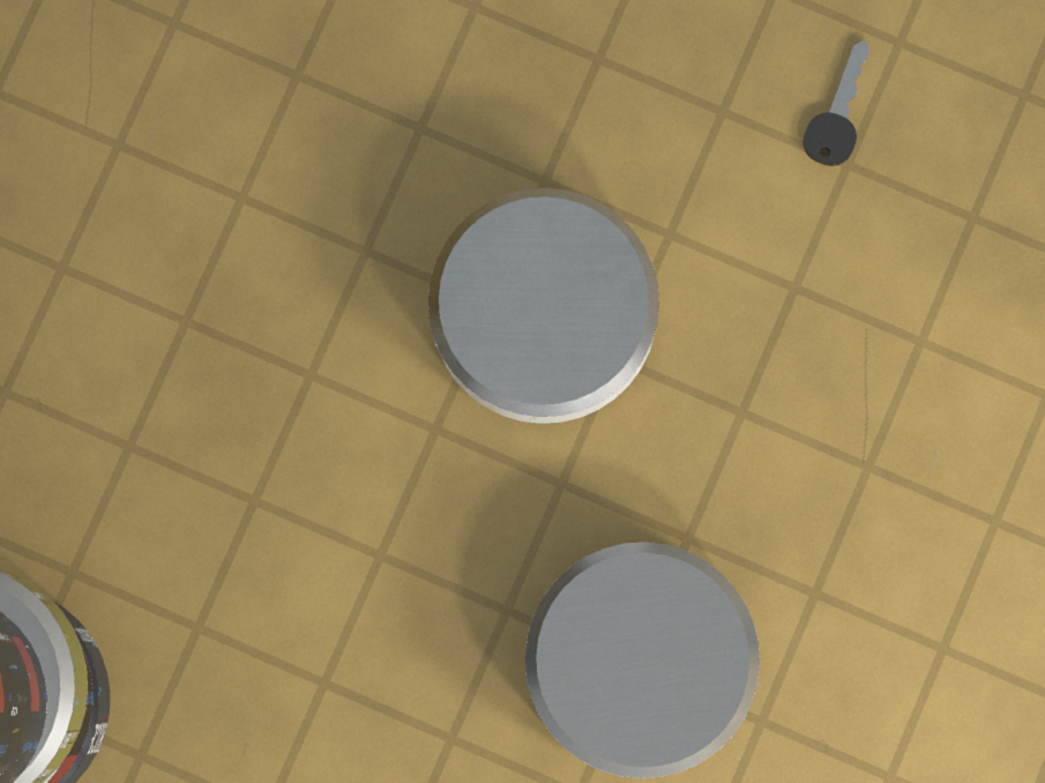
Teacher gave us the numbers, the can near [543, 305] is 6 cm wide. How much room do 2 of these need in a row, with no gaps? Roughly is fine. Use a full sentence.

That comes to 12 cm.

